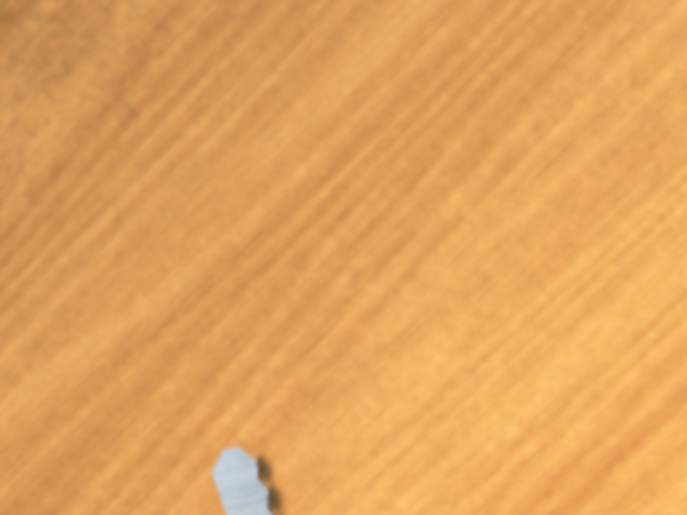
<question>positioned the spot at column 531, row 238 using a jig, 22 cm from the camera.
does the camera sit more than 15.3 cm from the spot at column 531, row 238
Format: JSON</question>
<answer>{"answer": true}</answer>
